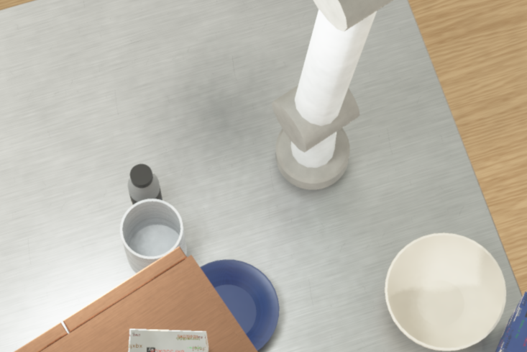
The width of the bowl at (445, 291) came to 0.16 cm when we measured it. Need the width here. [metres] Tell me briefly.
It looks closer to 0.16 metres, so I'd double-check that 0.16 cm.

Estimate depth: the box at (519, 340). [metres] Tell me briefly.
The depth is 2.02 metres.

